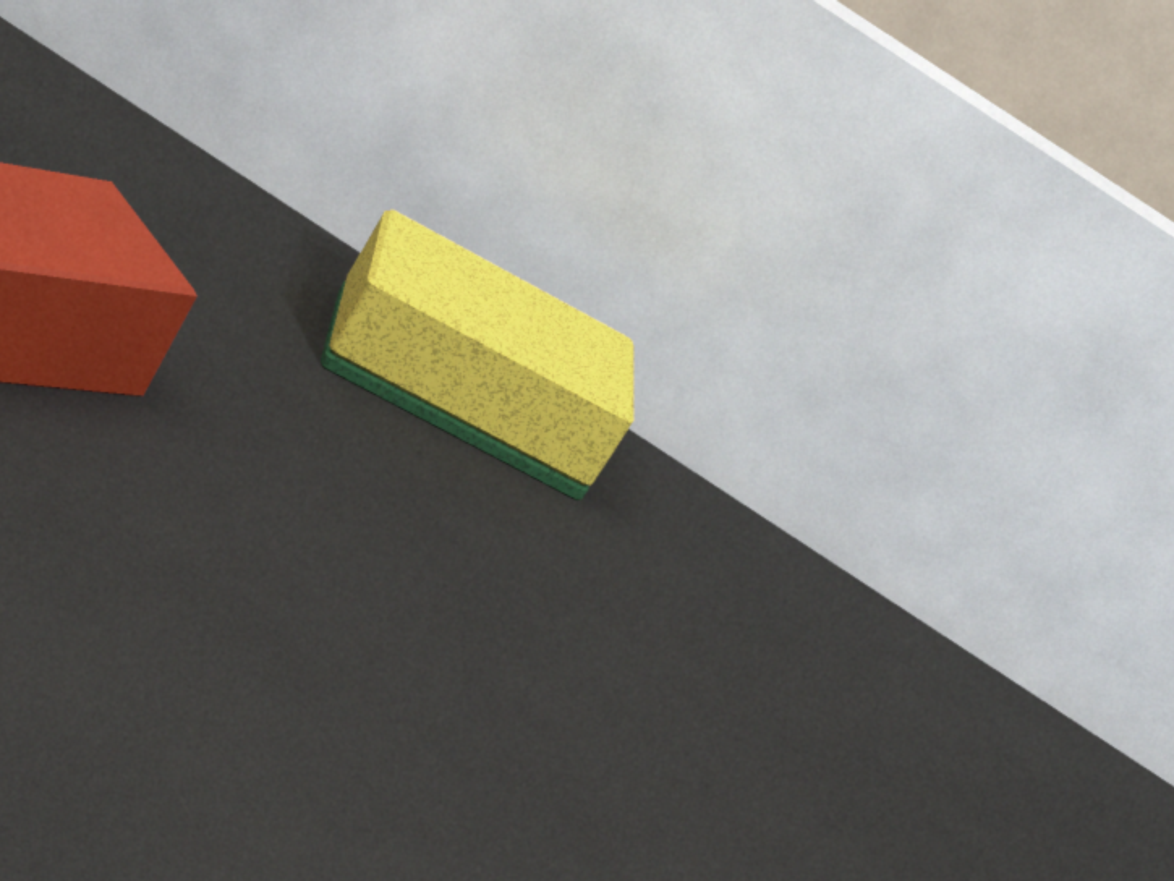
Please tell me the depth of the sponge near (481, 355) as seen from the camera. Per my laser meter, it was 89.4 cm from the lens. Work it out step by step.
Distance = 89.4 cm (your figure)
So the depth is 89.4 cm.
